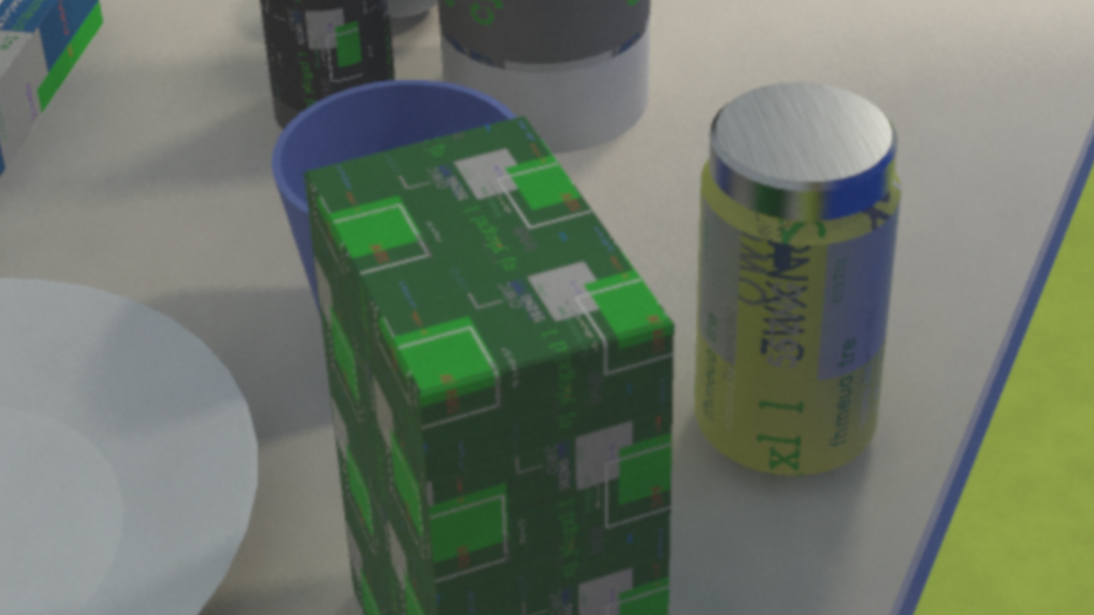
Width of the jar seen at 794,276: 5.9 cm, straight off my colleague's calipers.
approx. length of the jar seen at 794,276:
12.8 cm
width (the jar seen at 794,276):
5.9 cm
